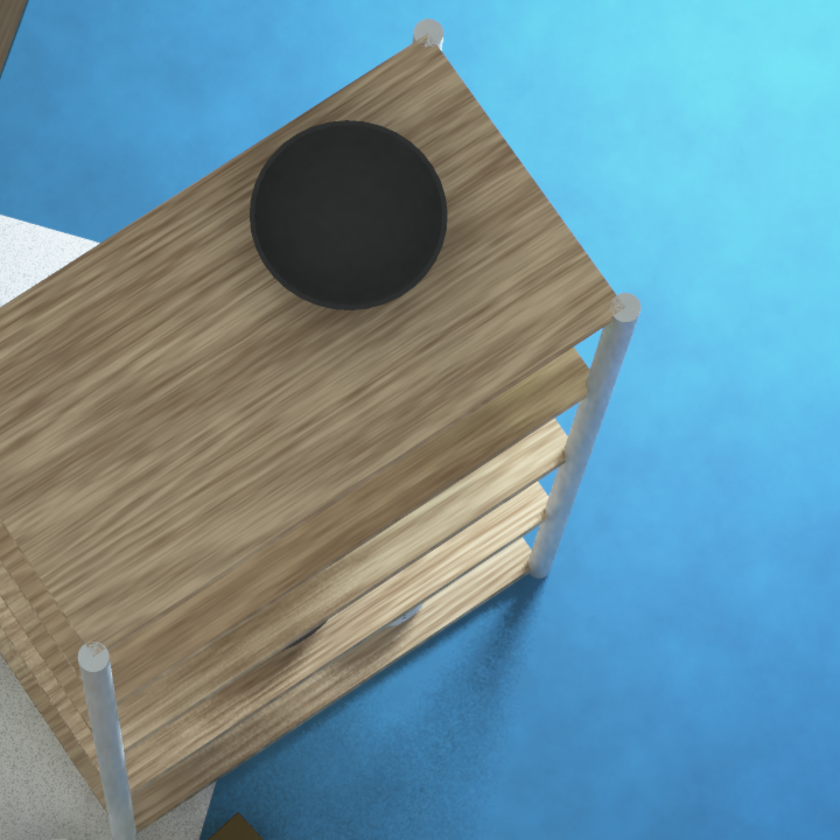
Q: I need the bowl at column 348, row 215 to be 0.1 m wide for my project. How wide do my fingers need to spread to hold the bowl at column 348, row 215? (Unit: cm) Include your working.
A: Depth: about 248.4 cm
Edges: (250, 215), (447, 215)
Size in the image = 447 - 250 = 197 px
Focal length: about 4230 px
True size = depth * size in the image / focal length = 248.4 * 197 / 4230 = 11.6 cm
